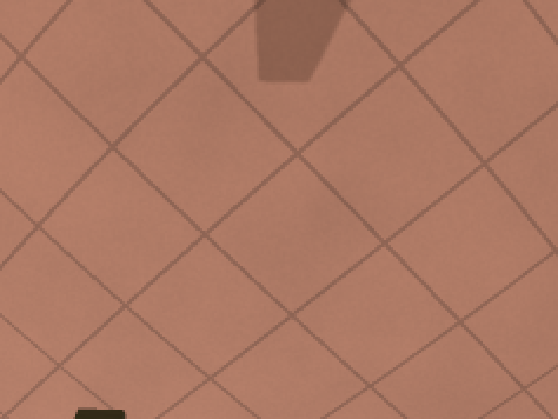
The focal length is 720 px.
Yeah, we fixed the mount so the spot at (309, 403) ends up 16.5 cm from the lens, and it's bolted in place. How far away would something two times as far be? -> That comes to 33 cm.
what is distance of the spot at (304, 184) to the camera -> It's 14.3 cm away.
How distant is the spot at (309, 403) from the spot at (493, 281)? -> It comes to 5.2 cm.
